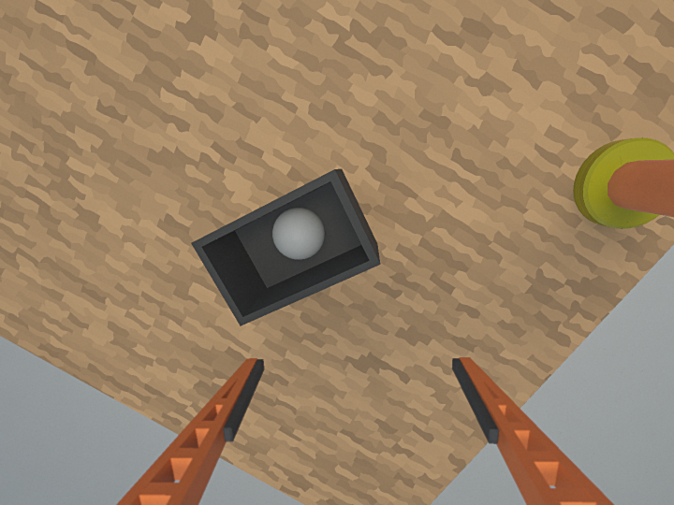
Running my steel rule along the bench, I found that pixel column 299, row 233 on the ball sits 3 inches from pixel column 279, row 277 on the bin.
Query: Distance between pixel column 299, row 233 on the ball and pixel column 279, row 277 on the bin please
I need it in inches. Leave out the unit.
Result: 3
